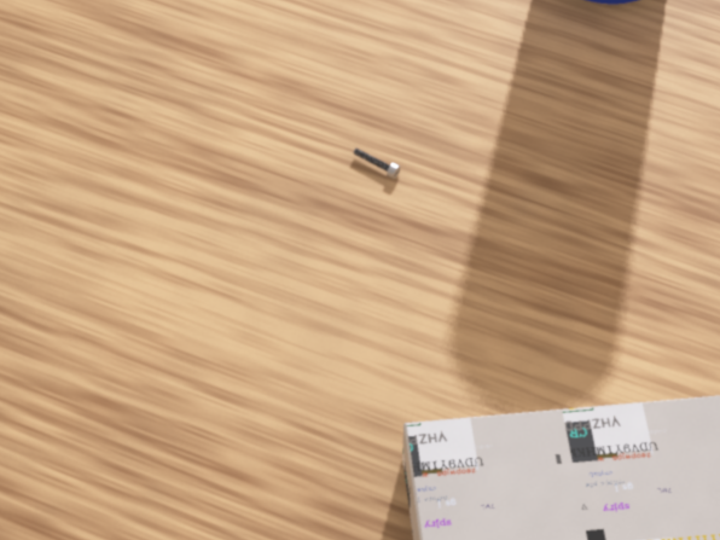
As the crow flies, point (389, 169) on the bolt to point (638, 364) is 0.12 m.
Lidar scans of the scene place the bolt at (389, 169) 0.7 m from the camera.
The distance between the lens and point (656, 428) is 0.62 m.
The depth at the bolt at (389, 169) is 0.7 m.
